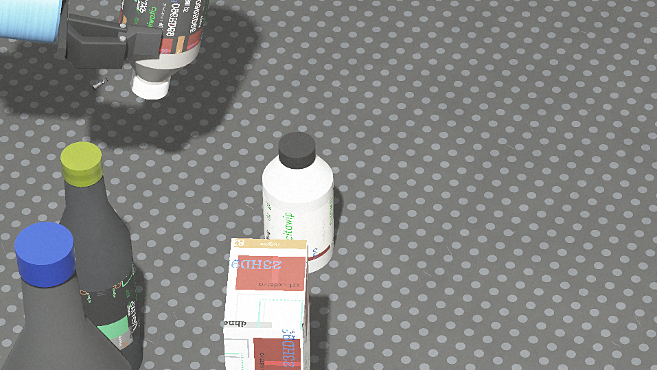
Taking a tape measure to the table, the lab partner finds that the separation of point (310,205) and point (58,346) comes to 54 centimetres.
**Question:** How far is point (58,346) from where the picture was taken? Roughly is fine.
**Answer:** 98 centimetres

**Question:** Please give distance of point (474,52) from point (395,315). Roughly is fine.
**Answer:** 28 centimetres

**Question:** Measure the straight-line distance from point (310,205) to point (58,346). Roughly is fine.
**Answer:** 54 centimetres

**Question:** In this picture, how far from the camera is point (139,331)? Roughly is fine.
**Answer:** 147 centimetres

